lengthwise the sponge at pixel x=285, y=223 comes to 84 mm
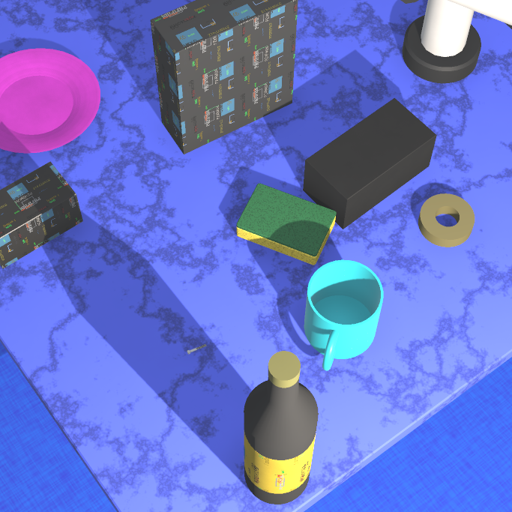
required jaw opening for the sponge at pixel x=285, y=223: 56 mm
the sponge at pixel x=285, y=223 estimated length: 84 mm
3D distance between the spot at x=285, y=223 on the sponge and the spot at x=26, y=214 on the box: 239 mm
